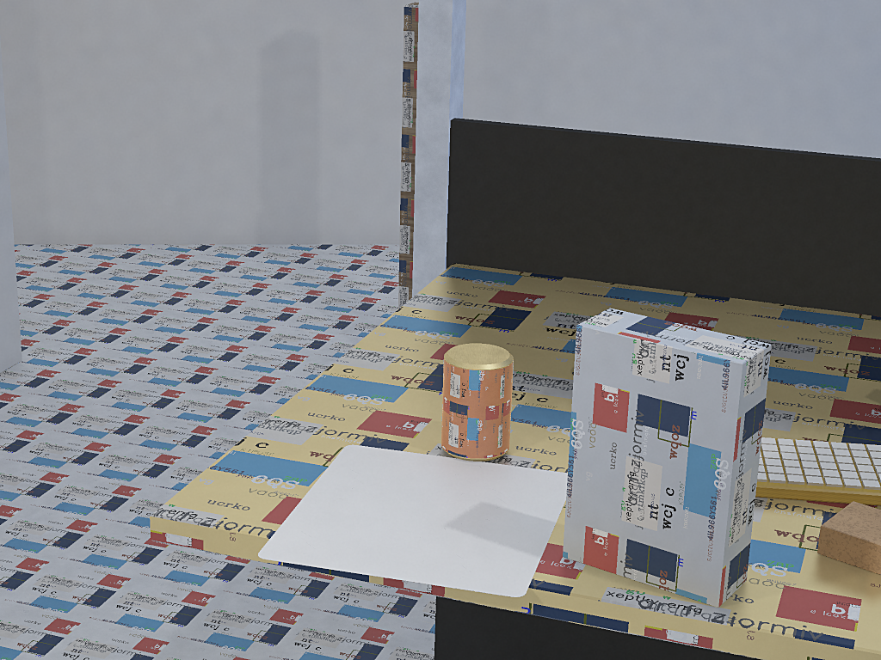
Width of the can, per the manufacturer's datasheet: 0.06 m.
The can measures 0.06 m across.
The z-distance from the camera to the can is 1.31 m.
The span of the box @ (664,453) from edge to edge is 0.14 m.
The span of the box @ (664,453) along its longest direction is 0.2 m.
